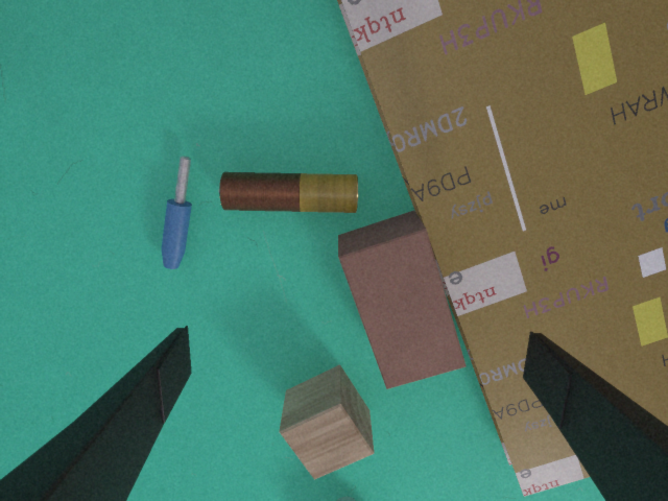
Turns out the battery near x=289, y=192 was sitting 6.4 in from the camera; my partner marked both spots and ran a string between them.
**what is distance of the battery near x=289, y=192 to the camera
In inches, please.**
It's 6.4 in away.

